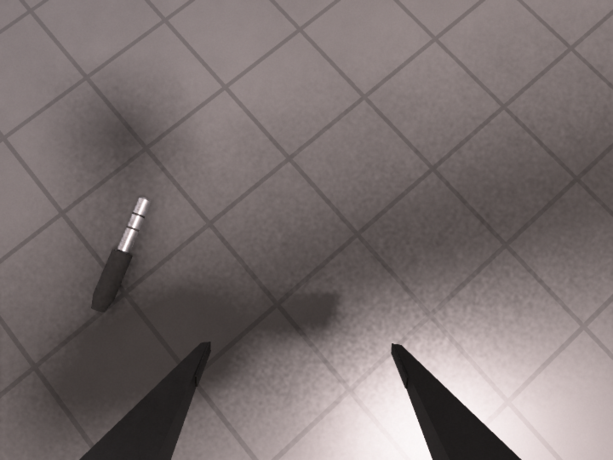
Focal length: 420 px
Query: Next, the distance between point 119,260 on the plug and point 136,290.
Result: Around 1.8 centimeters
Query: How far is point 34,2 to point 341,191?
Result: Around 21 centimeters
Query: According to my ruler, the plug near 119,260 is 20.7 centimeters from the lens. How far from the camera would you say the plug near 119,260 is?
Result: 20.7 centimeters
